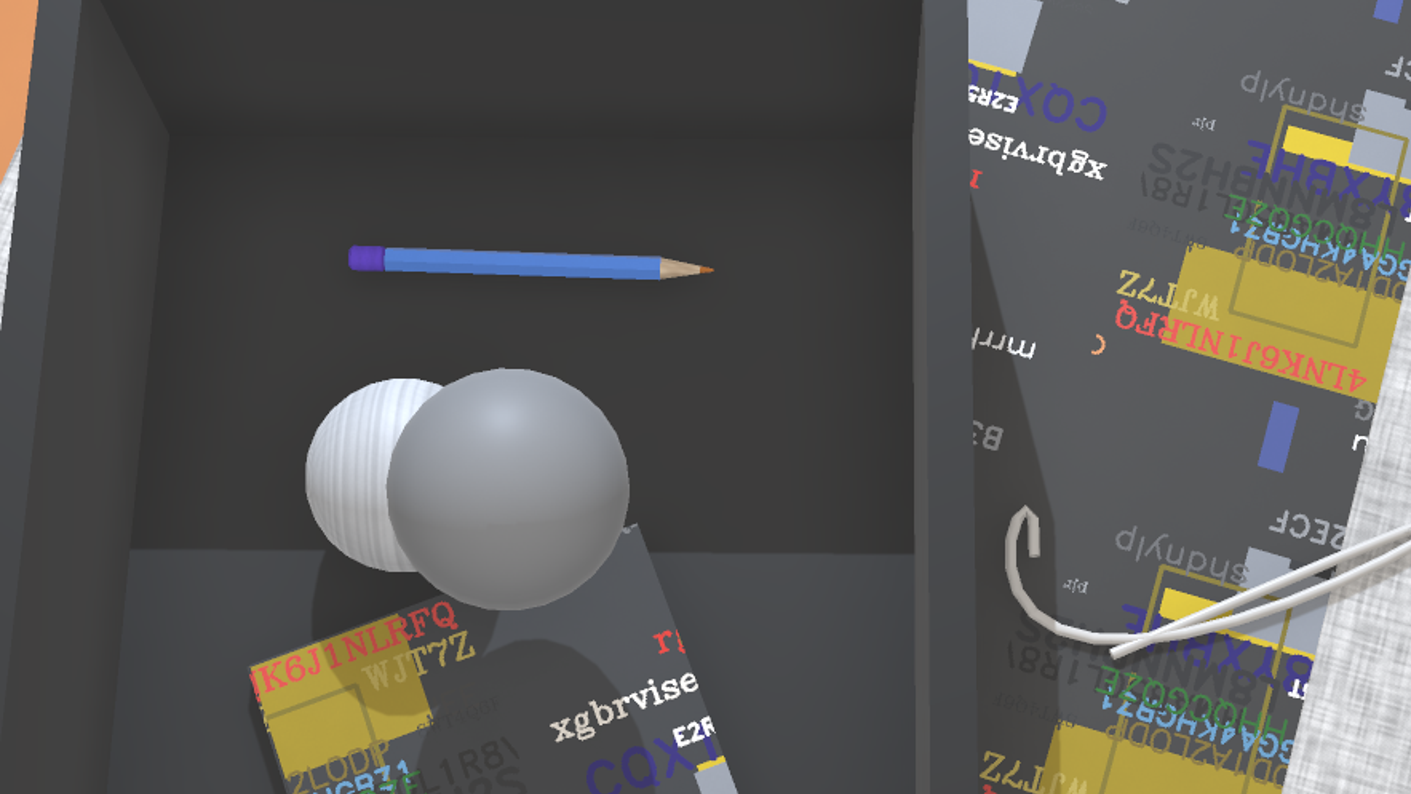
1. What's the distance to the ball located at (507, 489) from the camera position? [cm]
78.9 centimetres
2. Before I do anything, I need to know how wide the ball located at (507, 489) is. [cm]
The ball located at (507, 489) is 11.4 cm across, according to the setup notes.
11.4 centimetres
